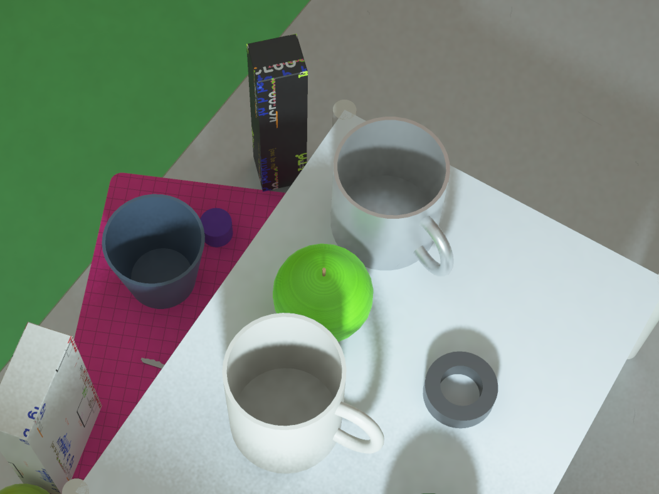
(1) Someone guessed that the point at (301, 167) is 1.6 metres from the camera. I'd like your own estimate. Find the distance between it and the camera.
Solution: approx. 1.22 metres
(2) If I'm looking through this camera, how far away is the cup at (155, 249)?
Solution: approx. 1.21 metres
